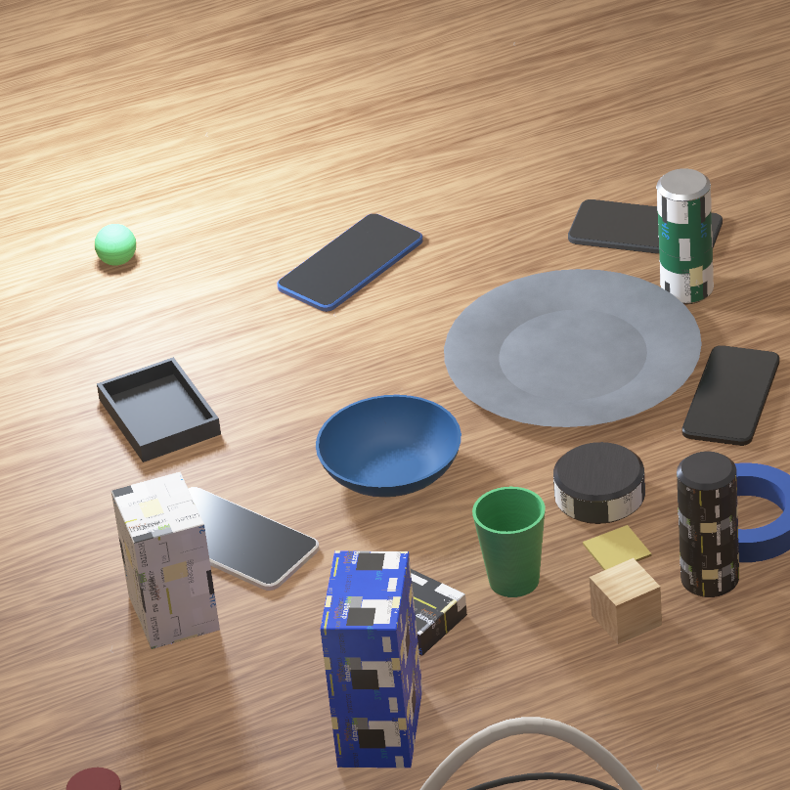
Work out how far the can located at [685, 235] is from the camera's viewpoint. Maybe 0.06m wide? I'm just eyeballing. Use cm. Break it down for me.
True span ≈ 5.1 cm
Edges: (659, 236), (711, 235)
Apparent span = √((711 - 659)² + (236 - 235)²) = 52 px
Focal length ≈ 3520 px
Depth = focal length × true span / apparent span = 3520 × 5.1 / 52 = 345.2 cm
